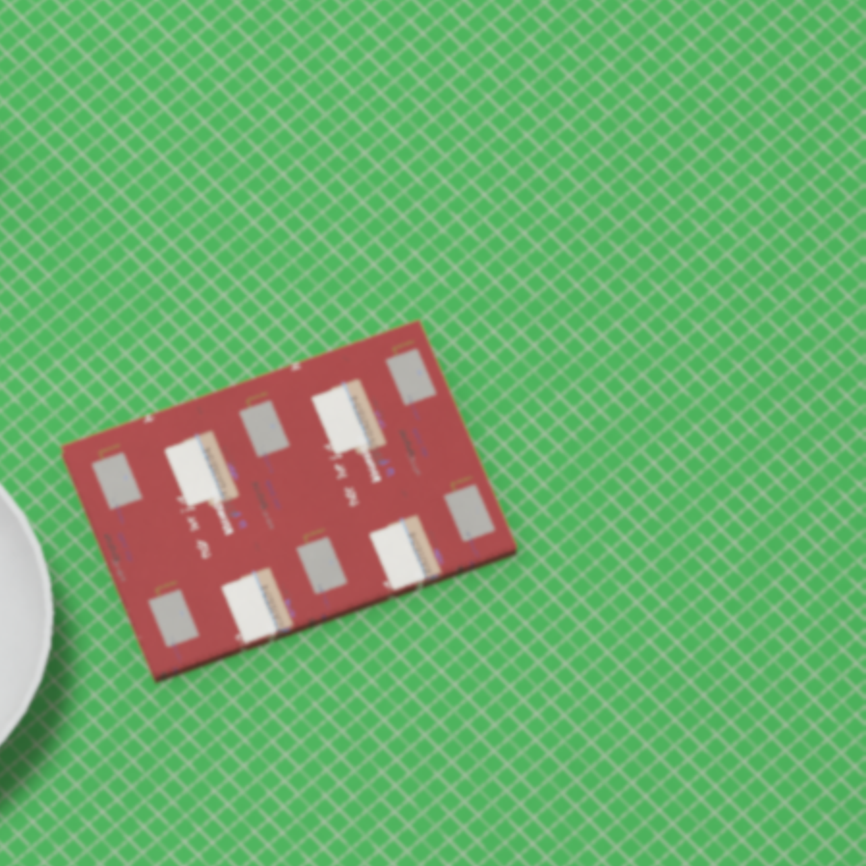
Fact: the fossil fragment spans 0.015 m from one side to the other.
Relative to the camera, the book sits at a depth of 4 m.
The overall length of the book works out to 0.2 m.
